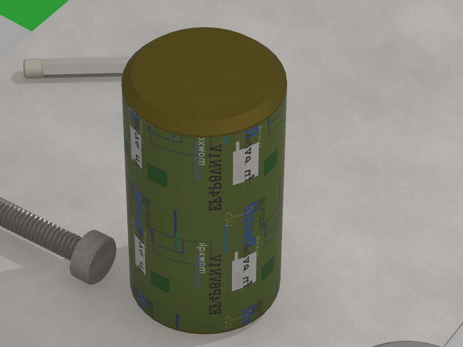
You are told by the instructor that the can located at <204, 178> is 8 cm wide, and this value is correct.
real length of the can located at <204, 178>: 16 cm
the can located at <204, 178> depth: 96 cm
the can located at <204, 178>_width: 8 cm
